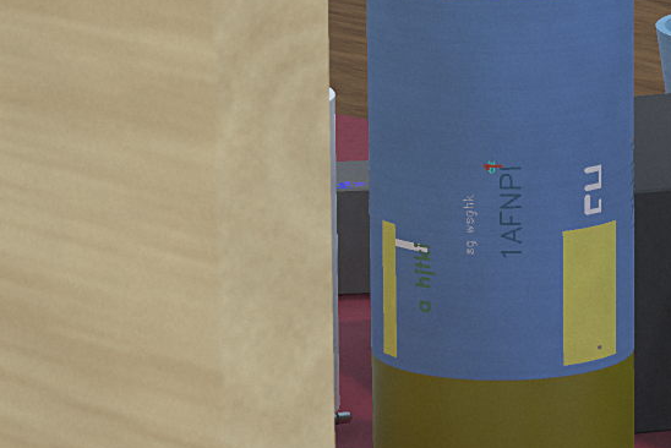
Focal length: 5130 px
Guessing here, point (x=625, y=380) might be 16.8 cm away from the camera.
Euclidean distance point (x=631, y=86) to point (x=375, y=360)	10.9 cm
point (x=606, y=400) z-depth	146.6 cm
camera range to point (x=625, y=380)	147.3 cm
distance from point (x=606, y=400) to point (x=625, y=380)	1.1 cm
